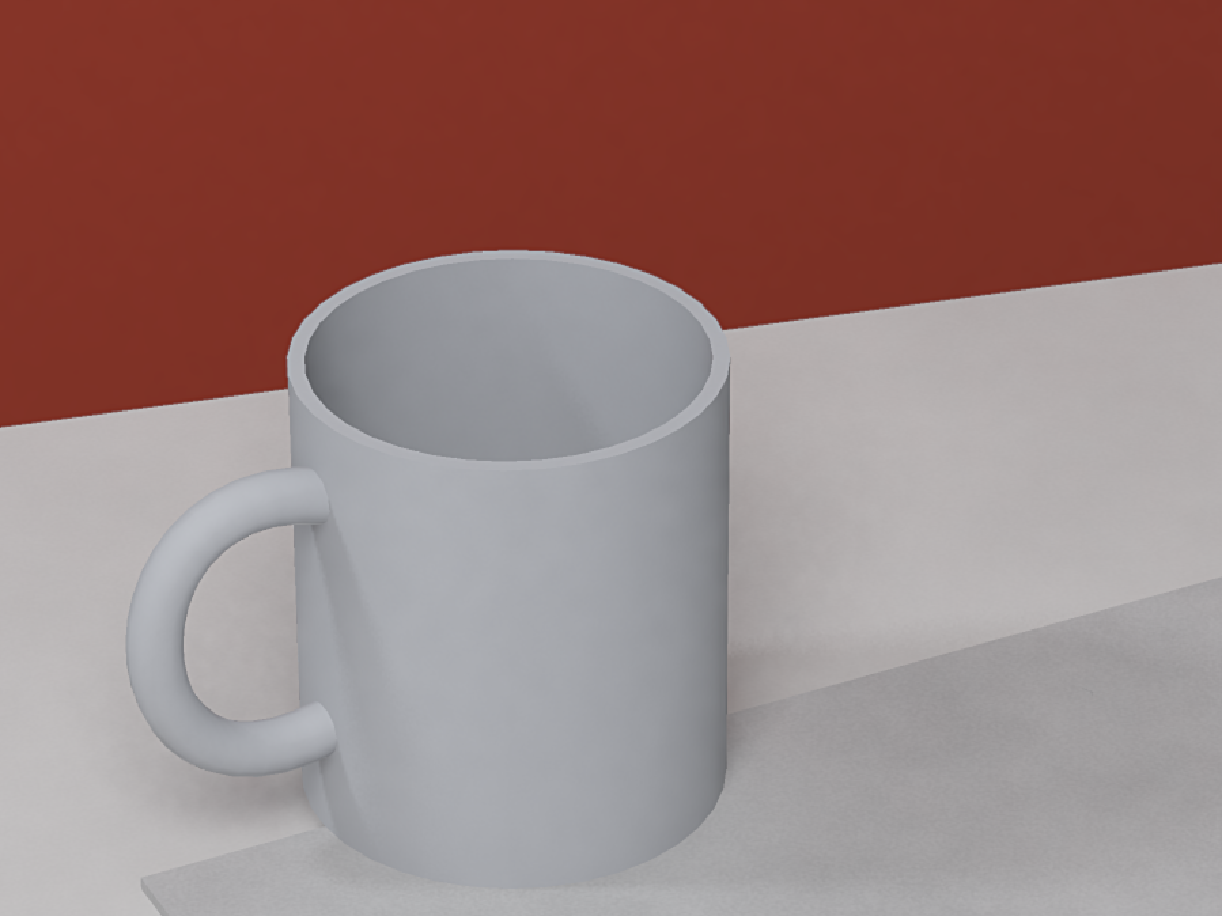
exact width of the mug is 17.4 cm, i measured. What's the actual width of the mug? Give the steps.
True size ~ 17.4 cm (from the question)
There's nothing to calculate: the width is 17.4 cm.
